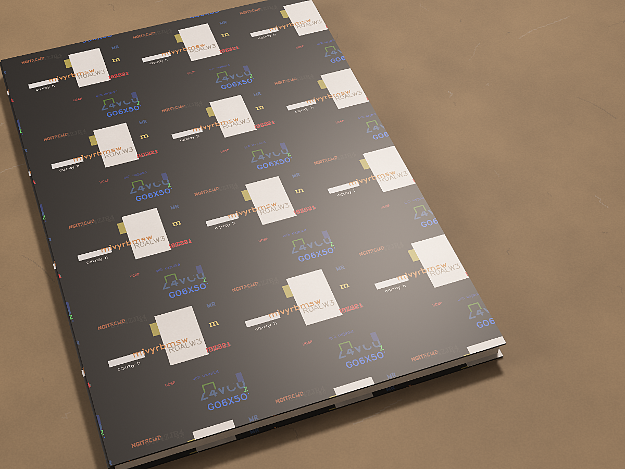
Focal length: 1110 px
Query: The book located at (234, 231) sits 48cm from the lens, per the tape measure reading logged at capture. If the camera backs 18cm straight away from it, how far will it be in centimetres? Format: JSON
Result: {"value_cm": 66}
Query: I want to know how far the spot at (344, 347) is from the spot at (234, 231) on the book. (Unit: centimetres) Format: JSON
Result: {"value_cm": 7.6}
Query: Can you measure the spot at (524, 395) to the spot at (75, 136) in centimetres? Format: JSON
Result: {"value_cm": 23.6}
